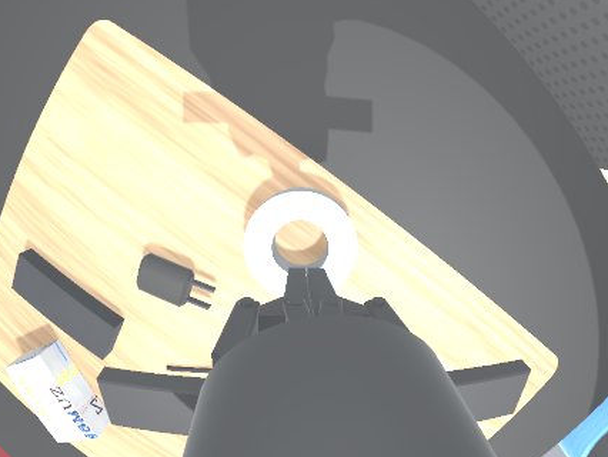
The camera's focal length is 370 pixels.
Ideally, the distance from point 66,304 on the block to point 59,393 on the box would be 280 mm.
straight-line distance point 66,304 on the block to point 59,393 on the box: 80 mm
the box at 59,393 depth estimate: 227 mm
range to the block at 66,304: 222 mm
